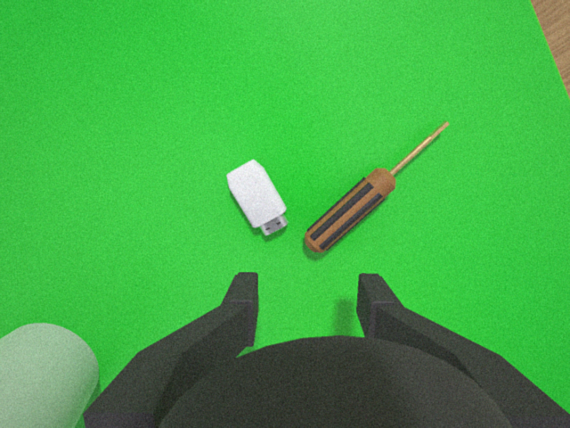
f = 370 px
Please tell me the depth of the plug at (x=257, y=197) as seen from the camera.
7.1 inches

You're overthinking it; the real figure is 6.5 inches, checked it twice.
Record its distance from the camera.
6.5 inches

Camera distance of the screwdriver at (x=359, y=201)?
6.4 inches

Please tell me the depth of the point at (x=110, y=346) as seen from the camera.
7.9 inches

